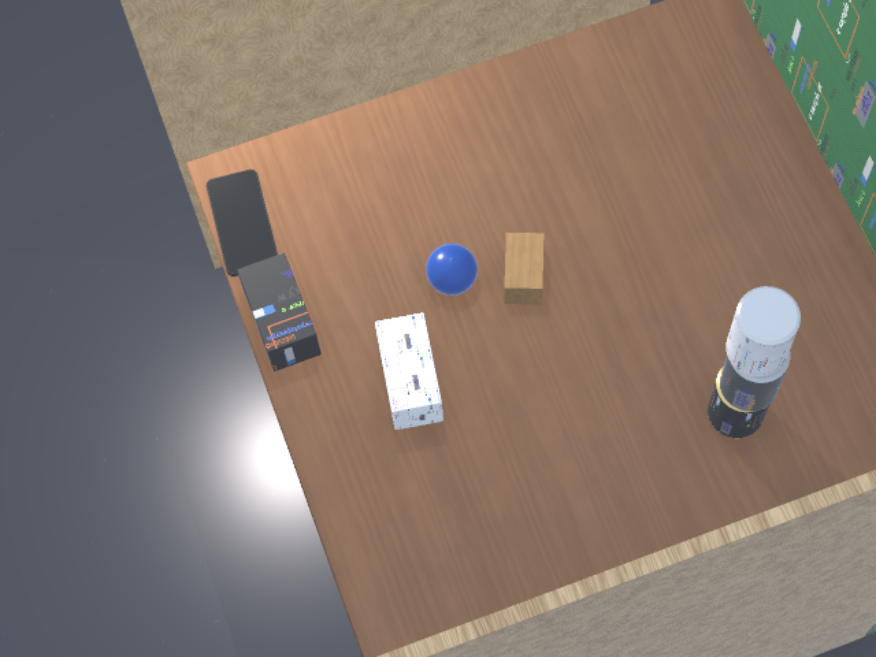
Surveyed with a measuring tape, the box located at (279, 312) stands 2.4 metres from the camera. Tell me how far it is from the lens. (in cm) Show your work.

Distance from the camera ≈ 240.0 cm (your figure)
There's nothing to calculate: the depth is 240.0 cm.
